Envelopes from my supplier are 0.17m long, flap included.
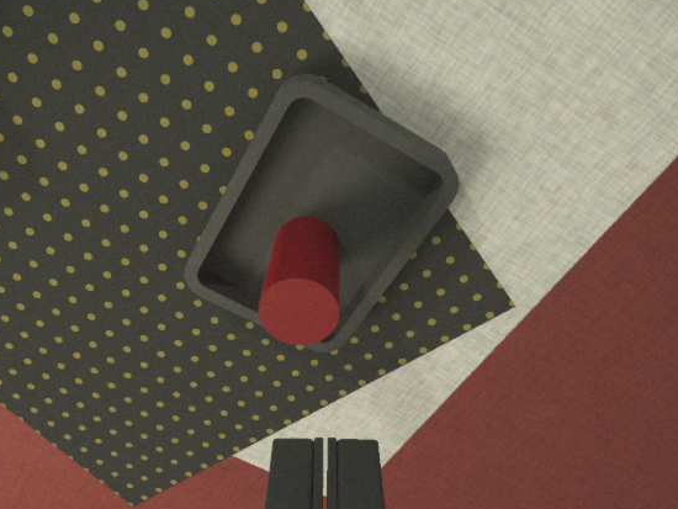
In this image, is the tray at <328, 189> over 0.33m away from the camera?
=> No
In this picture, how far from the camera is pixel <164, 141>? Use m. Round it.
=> 0.26m
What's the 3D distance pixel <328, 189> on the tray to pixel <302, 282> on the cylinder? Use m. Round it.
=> 0.06m
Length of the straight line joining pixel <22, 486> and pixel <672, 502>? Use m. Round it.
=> 1.55m
